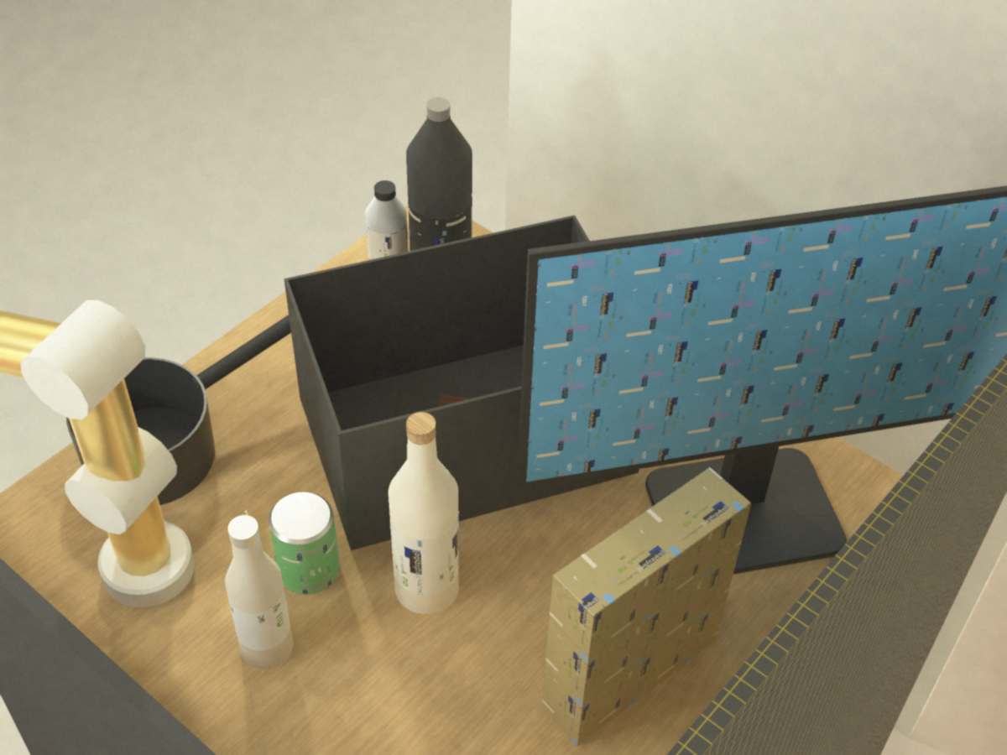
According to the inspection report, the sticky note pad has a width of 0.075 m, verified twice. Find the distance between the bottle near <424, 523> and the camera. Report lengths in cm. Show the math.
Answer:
Real span ≈ 7.3 cm
Edge pixels: (390, 513), (458, 512)
Span in pixels = sqrt((458 - 390)^2 + (513 - 512)^2) = 68 px
Focal length ≈ 1370 px
Depth = focal length * real span / span in pixels = 1370 * 7.3 / 68 = 147.1 cm
